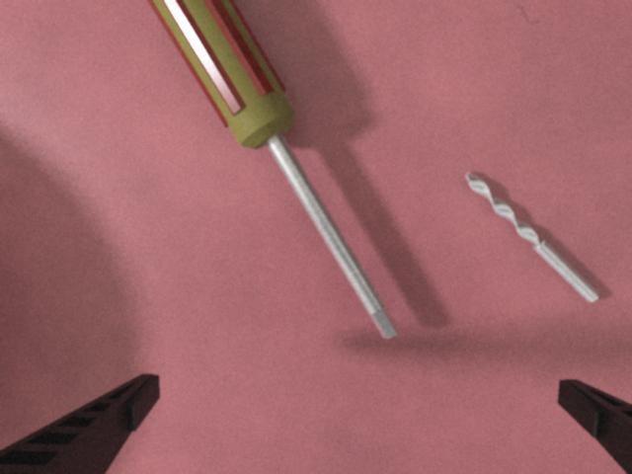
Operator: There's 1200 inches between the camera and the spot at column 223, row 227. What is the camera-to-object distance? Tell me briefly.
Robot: It looks closer to 5.8 inches, so I'd double-check that 1200 inches.
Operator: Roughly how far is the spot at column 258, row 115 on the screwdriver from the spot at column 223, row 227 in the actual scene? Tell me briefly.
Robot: That's roughly 1.7 inches.
